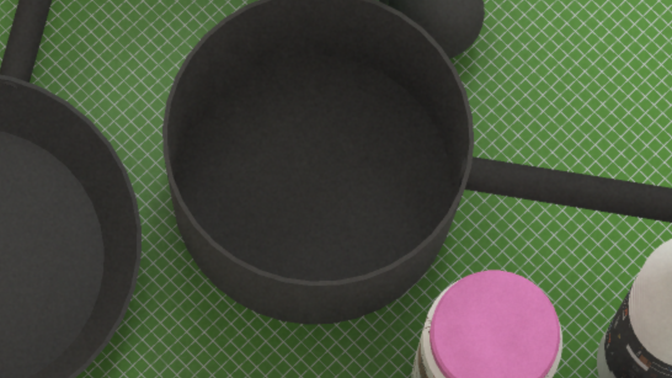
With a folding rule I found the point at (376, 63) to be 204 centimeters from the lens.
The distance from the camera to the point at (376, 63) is 204 centimeters.
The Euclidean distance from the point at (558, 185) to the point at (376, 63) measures 22 centimeters.
